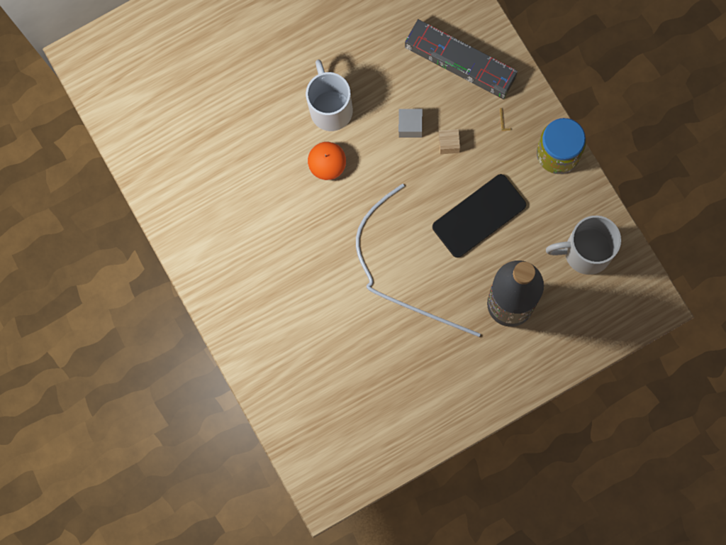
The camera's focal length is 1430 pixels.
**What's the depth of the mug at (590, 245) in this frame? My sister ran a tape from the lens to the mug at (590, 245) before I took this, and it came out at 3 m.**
3 m.

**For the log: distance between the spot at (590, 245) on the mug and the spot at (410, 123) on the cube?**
0.46 m.

